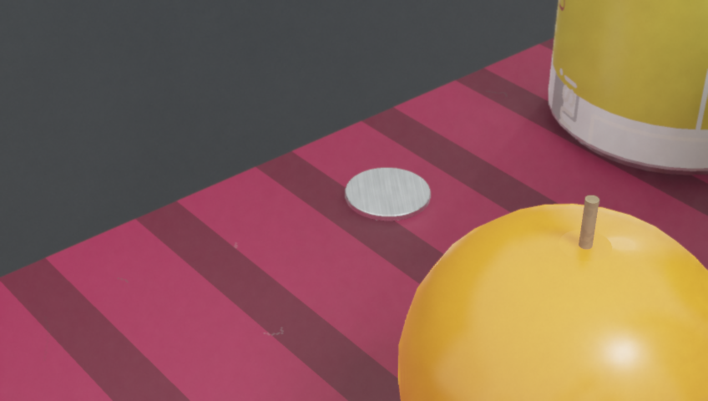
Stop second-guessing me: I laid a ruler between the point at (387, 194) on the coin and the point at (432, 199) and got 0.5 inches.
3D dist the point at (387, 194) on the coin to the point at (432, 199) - 0.5 inches
